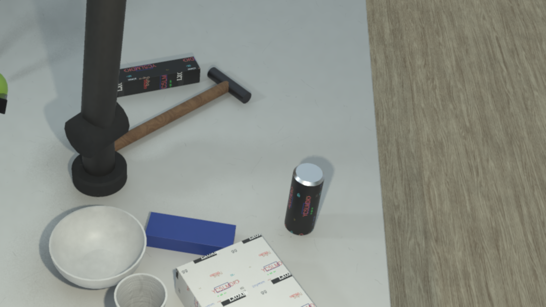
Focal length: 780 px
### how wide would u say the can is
0.05 meters

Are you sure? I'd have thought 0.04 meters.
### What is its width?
0.05 meters

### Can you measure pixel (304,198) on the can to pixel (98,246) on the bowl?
0.36 meters

